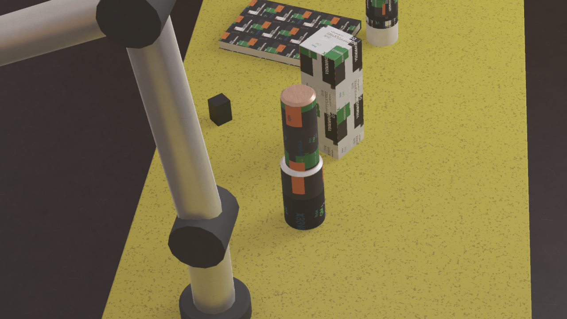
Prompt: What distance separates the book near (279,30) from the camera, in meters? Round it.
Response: About 2.4 meters.

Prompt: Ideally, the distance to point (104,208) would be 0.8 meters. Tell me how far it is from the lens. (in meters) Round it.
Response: About 3.2 meters.

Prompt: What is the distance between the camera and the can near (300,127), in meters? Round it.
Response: About 1.8 meters.

